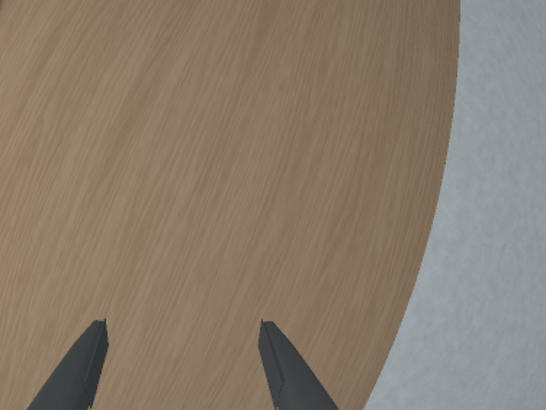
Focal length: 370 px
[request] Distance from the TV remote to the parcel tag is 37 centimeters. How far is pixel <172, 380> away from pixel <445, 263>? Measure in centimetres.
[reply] 138.8 cm
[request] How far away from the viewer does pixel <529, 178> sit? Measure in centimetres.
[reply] 166.9 cm
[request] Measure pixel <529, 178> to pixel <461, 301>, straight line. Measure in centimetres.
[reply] 76.4 cm
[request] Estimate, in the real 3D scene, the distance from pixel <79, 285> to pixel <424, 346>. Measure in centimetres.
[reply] 147.5 cm
